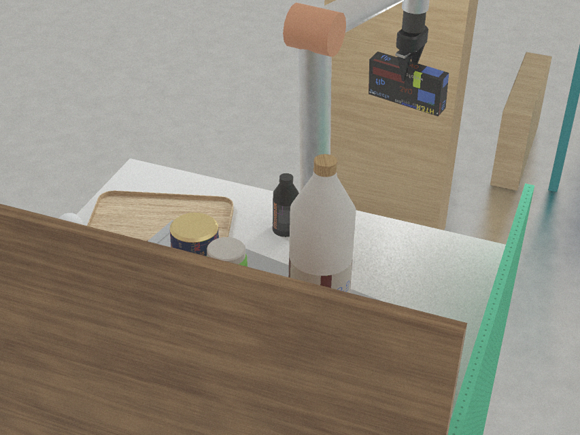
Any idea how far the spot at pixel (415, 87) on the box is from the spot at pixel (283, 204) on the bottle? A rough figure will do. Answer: 39 centimetres
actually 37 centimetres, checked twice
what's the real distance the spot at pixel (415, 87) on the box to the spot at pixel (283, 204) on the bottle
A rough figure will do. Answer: 37 centimetres
